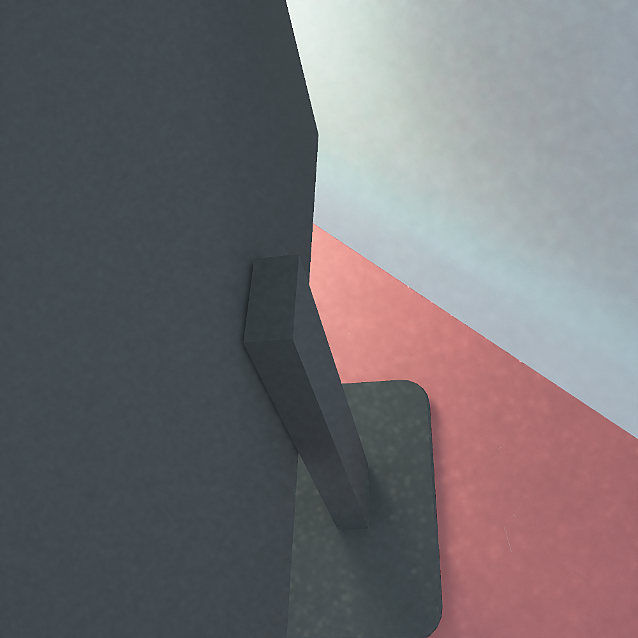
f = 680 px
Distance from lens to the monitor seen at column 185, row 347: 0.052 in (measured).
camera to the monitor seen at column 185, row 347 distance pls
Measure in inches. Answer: I think there's been a mix-up: it looks like 10.4 in, not 0.052 in.
